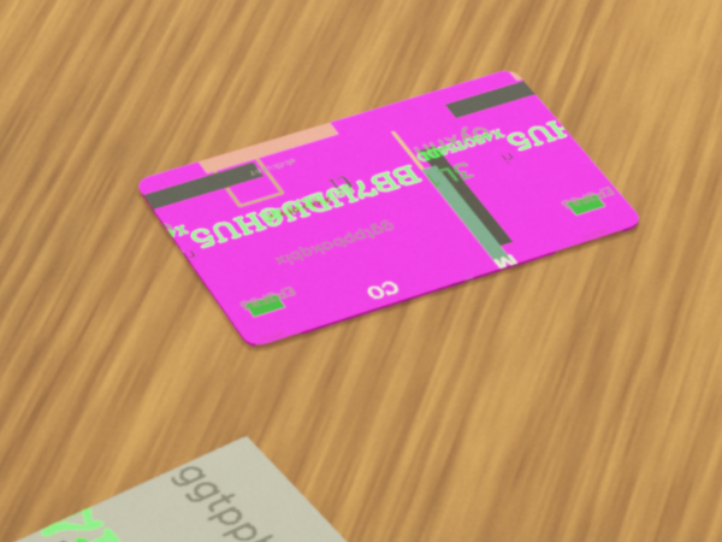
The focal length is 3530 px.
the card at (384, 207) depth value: 0.7 meters
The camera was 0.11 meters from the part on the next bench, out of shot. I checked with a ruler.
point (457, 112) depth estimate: 0.723 meters
